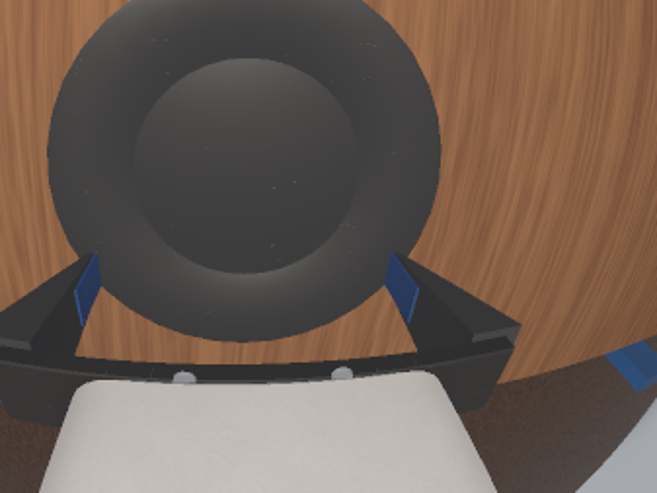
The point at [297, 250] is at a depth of 10.4 inches.
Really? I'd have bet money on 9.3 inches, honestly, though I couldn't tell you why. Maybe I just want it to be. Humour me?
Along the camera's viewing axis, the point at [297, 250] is 10.4 inches out.
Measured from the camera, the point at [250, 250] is 10.1 inches away.
